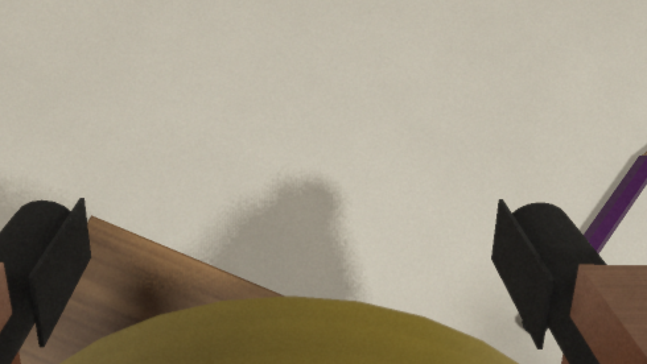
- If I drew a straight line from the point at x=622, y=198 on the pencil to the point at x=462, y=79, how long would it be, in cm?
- 7.1 centimeters
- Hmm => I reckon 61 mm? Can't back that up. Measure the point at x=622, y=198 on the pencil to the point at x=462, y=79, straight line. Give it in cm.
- 7.1 centimeters
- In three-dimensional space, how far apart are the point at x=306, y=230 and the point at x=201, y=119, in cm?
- 5.6 centimeters
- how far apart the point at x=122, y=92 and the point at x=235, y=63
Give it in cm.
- 4.3 centimeters
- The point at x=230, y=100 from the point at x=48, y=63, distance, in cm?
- 6.9 centimeters
